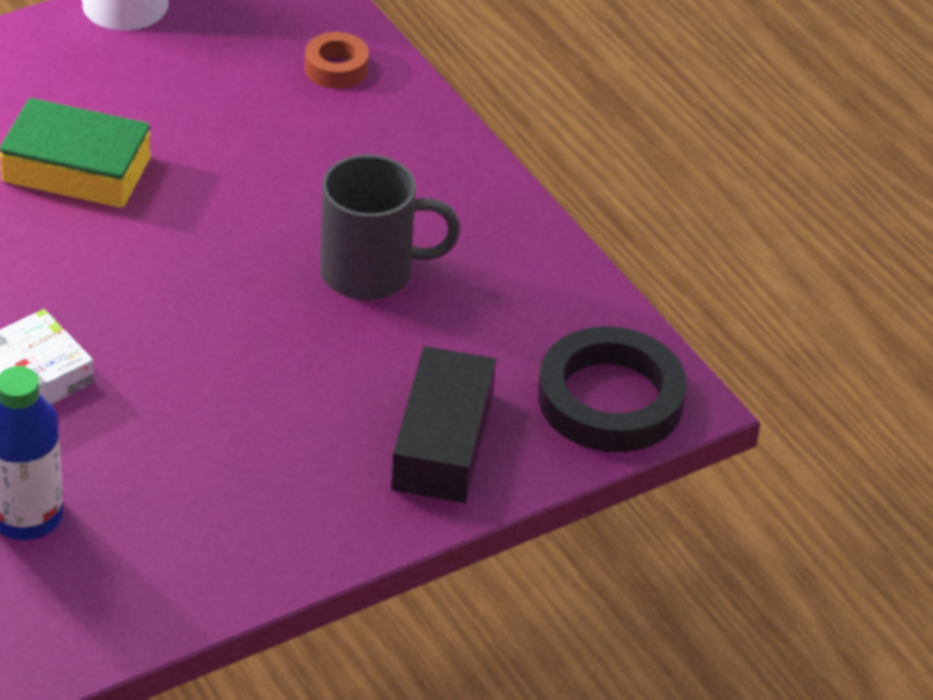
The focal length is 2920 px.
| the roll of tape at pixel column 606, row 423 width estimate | 11cm |
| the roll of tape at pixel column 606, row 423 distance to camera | 219cm |
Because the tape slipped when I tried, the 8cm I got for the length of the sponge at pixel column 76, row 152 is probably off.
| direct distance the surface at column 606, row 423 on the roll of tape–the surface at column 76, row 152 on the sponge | 50cm |
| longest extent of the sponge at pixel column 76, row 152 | 12cm |
